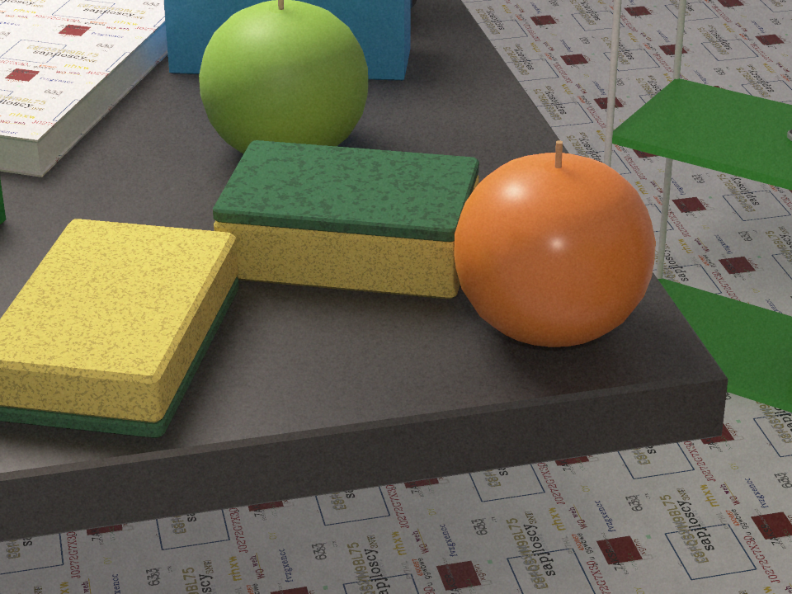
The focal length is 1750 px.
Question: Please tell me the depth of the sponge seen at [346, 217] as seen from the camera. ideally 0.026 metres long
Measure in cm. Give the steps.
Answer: Real size ≈ 9.7 cm
Opposite edges: (215, 205), (455, 227)
Size in pixels = √((455 − 215)² + (227 − 205)²) = 241 px
Distance from the camera = focal length × real size ÷ size in pixels = 1750 × 9.7 ÷ 241 = 70.4 cm
